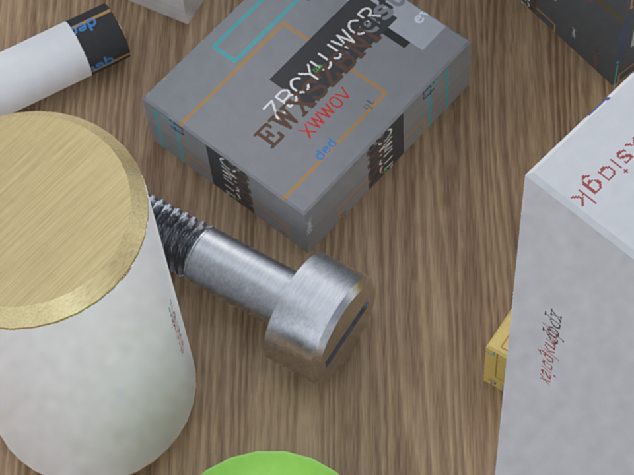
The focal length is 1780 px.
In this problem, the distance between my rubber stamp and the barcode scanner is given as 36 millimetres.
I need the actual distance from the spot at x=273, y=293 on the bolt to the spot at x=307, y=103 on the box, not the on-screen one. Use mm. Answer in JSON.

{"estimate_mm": 71}

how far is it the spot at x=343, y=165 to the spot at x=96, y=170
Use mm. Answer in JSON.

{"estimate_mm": 126}

